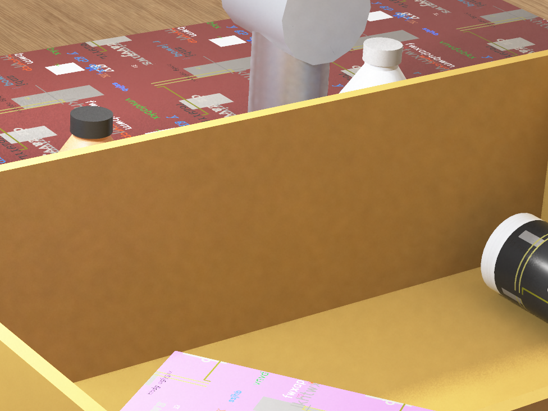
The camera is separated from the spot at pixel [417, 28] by 2.09 m.
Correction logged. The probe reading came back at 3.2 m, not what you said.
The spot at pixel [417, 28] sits 3.2 m from the camera.
